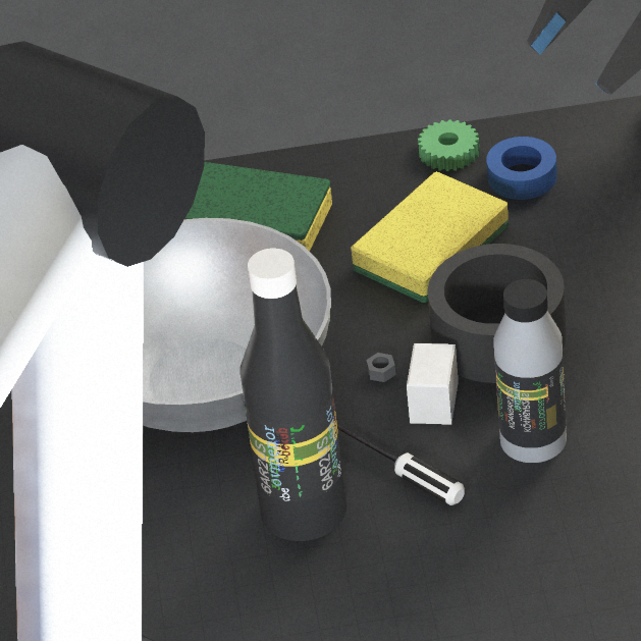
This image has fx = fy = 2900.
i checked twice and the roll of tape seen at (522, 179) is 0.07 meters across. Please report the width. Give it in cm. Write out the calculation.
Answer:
Actual span ≈ 7.0 cm (from the question)
No estimate is needed, so the answer is 7.0 cm.
